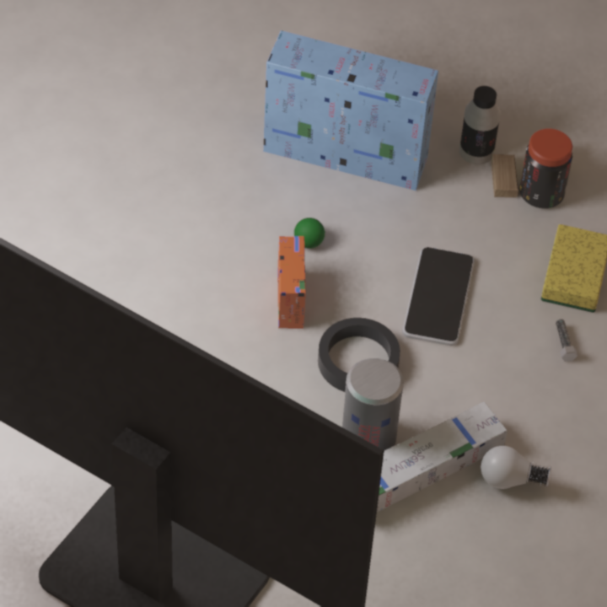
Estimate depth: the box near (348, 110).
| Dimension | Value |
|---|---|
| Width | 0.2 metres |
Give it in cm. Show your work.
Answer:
Physical size = 20.0 cm (your figure)
Edges: (266, 89), (430, 131)
Size in pixels = sqrt((430 - 266)^2 + (131 - 89)^2) = 169 px
Focal length ≈ 2150 px
Distance from the camera = focal length * physical size / size in pixels = 2150 * 20.0 / 169 = 254.4 cm
